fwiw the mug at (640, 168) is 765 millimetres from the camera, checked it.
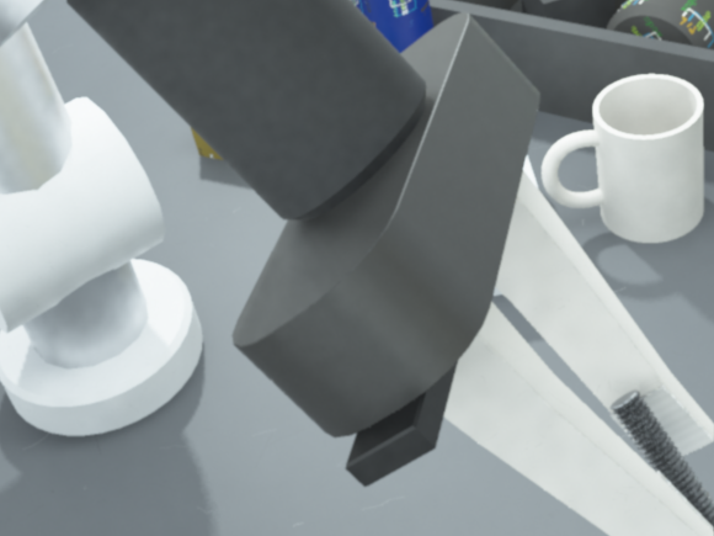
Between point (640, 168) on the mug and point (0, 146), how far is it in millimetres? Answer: 357 millimetres.
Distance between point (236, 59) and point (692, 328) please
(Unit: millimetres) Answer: 559 millimetres.
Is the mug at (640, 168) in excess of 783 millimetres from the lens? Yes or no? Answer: No.
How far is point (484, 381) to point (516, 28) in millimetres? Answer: 665 millimetres.
